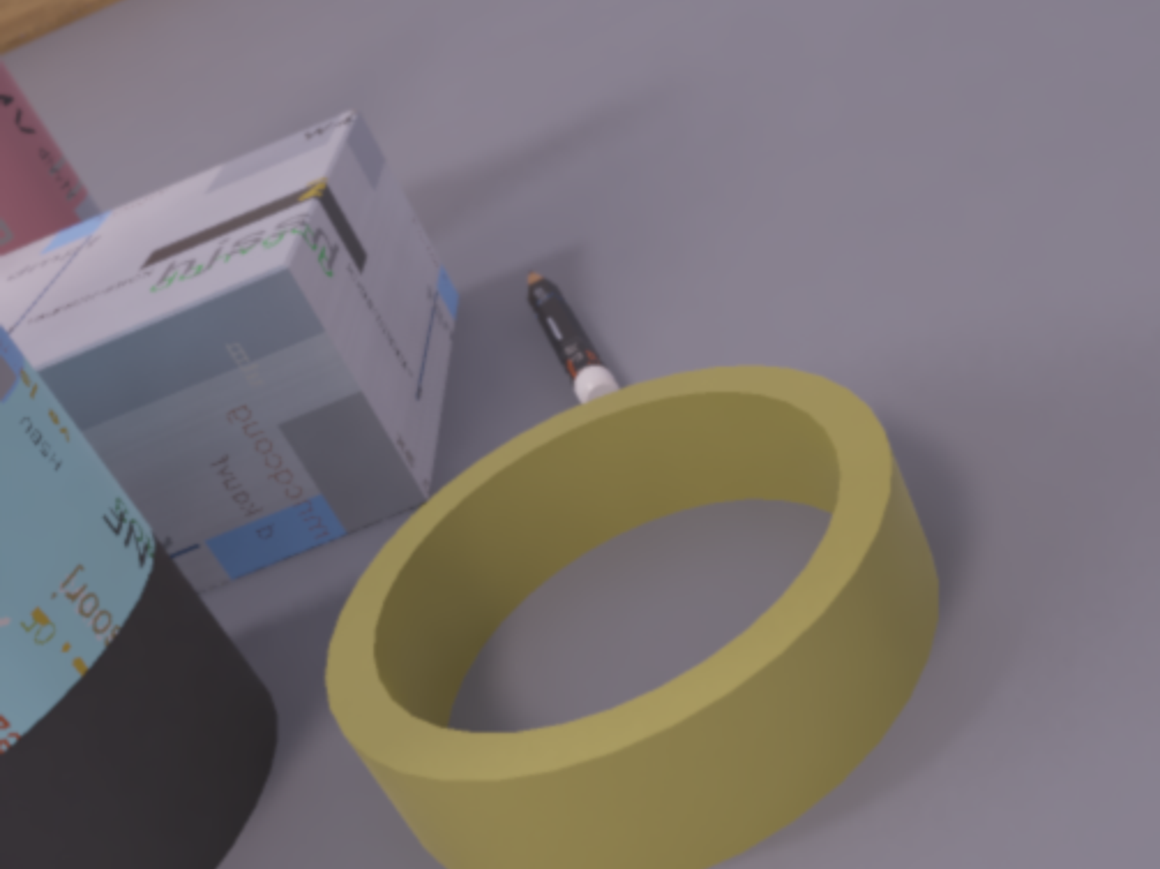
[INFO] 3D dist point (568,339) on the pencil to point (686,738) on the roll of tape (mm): 157
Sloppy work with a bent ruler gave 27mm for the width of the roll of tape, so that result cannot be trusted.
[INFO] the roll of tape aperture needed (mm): 82
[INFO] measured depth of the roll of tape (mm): 165
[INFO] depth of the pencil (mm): 310
